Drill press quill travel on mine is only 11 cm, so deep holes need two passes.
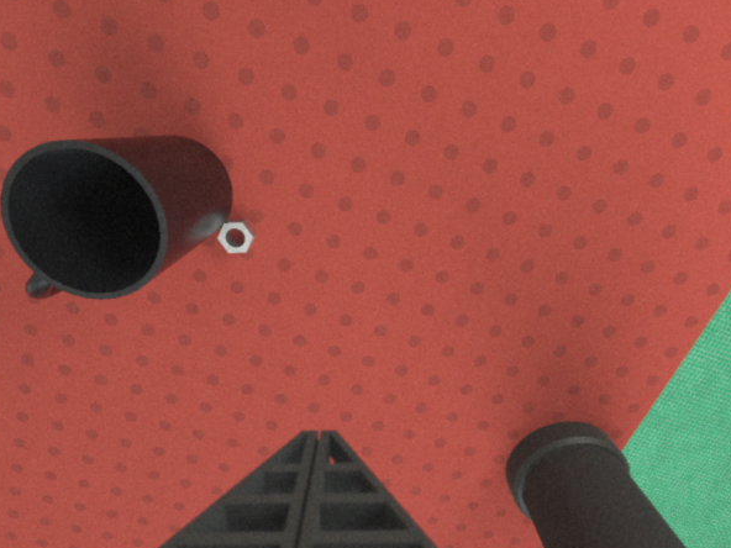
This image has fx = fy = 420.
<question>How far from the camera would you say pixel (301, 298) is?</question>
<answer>Maybe 28.5 cm.</answer>
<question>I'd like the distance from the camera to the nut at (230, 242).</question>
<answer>Depth: 26.4 cm.</answer>
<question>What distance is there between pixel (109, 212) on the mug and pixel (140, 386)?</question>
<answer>roughly 14 cm</answer>
